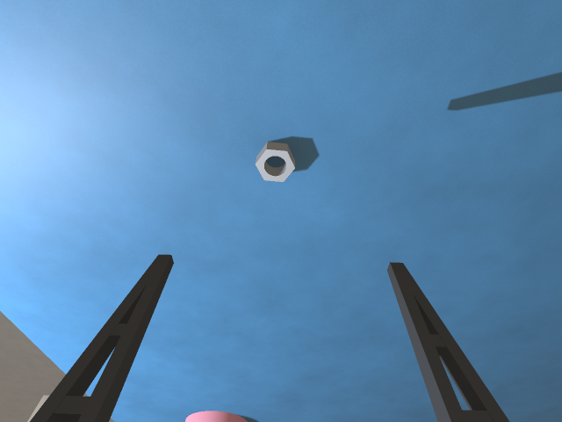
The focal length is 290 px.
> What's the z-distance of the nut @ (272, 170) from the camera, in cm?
16.9
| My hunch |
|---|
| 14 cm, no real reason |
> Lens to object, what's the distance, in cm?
16.9
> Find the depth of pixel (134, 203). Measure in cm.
19
